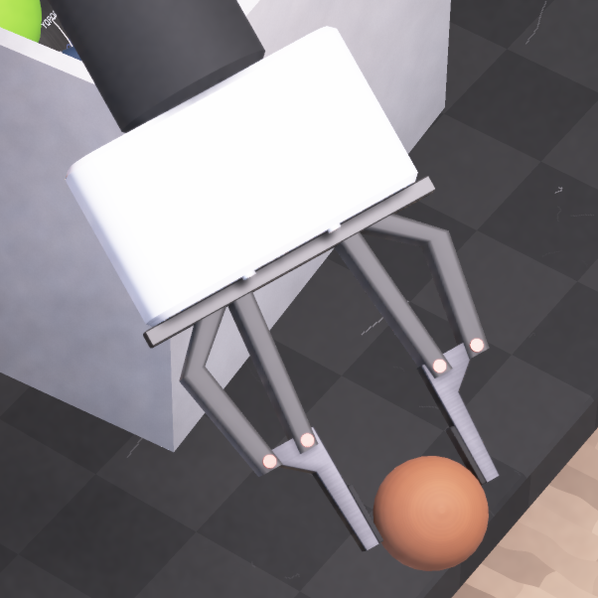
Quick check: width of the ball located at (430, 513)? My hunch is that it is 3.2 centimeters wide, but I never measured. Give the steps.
Depth ≈ 117.3 cm
Edge pixels: (378, 529), (484, 497)
Span in pixels = √((484 − 378)² + (529 − 497)²) = 111 px
Focal length ≈ 3430 px
True span = depth × span in pixels ÷ focal length = 117.3 × 111 ÷ 3430 = 3.8 cm
